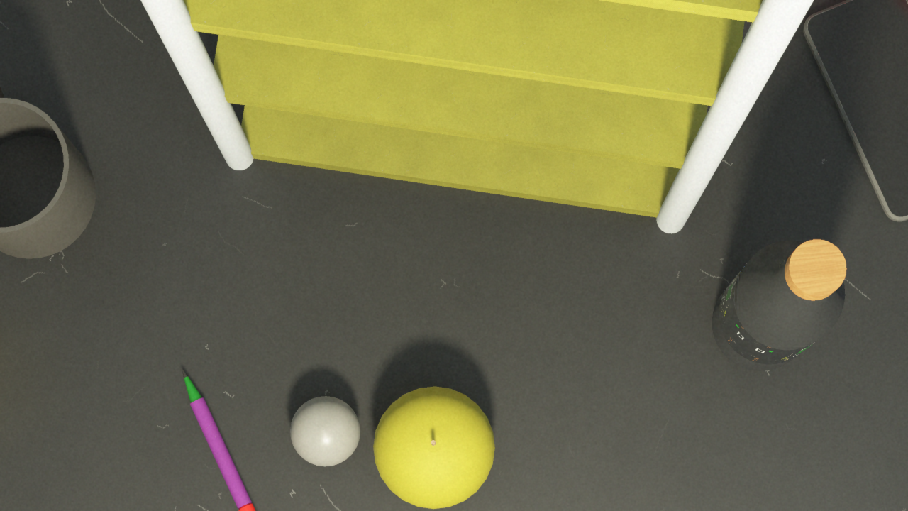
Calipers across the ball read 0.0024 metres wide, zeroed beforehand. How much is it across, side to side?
I think there's been a mix-up: it looks like 0.04 metres, not 0.0024 metres.
